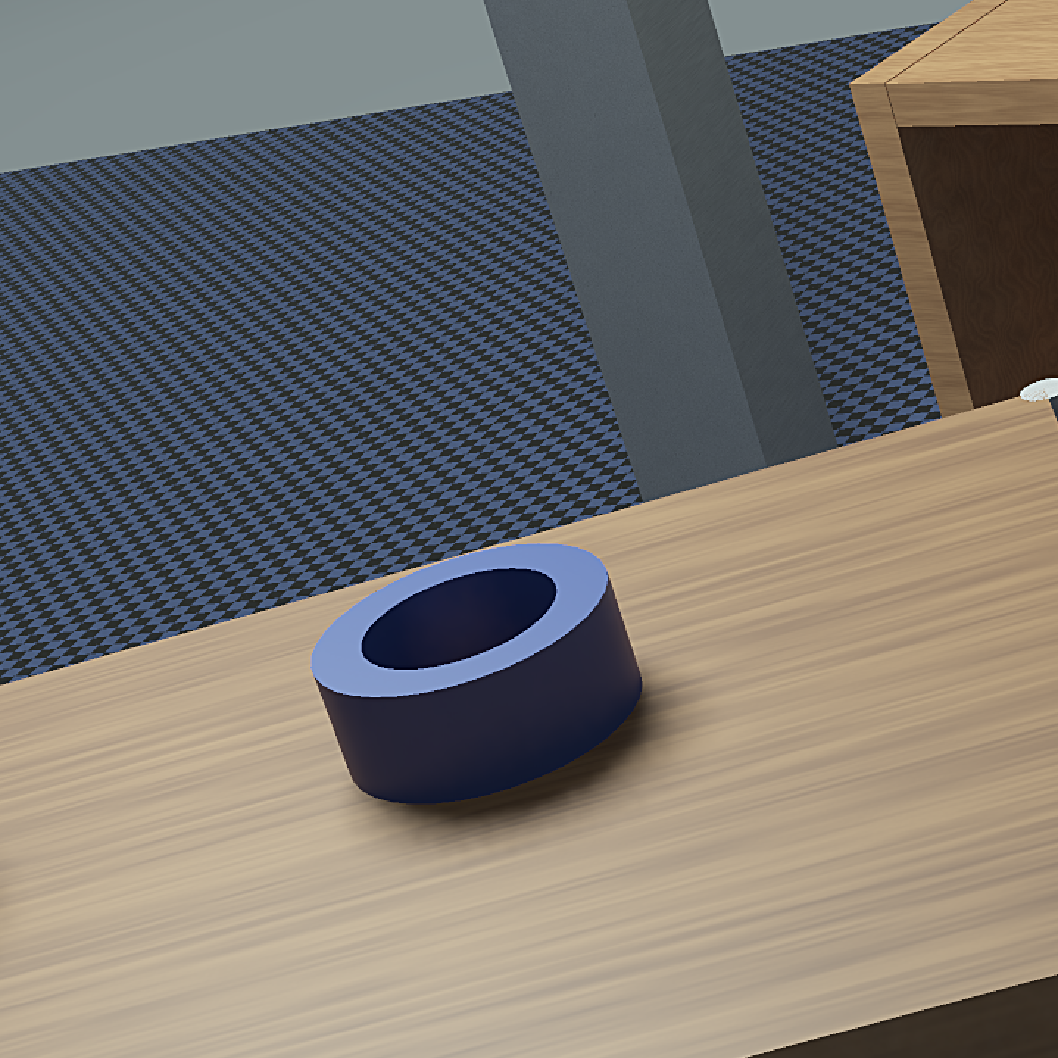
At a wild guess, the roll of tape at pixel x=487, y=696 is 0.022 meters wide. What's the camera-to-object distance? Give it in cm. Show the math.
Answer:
Real size ~ 4.7 cm
Endpoints: (331, 723), (624, 625)
Apparent size = sqrt((624 - 331)**2 + (723 - 625)**2) = 309 px
Focal length ~ 3590 px
Distance from the camera = focal length * real size / apparent size = 3590 * 4.7 / 309 = 54.6 cm
